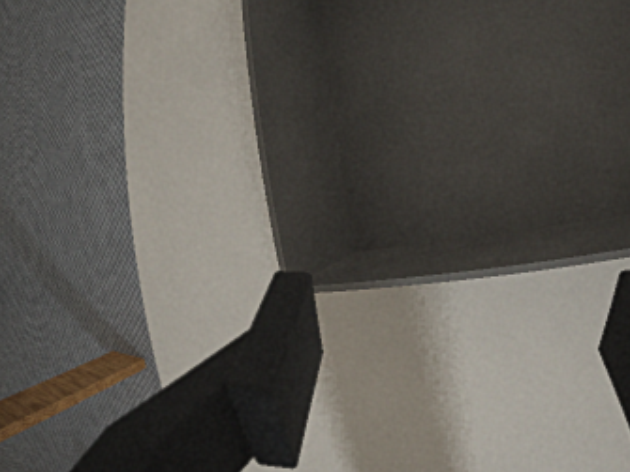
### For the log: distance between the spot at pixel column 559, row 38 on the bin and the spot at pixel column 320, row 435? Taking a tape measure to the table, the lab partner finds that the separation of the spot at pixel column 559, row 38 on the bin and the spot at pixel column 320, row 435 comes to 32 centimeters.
32 centimeters.

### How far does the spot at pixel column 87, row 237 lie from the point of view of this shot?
Approx. 189.7 centimeters.

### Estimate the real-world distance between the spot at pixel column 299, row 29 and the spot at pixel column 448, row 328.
Approx. 20.3 centimeters.

